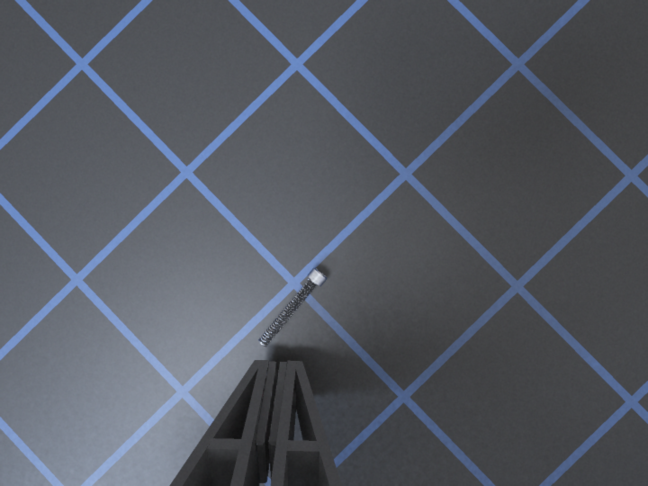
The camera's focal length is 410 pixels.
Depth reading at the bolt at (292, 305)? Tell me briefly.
The depth is 104mm.
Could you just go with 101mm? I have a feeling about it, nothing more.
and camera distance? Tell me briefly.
The bolt at (292, 305) sits about 104mm away.
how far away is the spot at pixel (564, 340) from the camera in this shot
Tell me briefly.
Roughly 106mm from the viewpoint.
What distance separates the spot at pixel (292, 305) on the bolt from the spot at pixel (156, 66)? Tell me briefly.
Around 74mm.
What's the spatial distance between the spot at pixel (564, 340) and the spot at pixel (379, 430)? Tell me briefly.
Approximately 54mm.
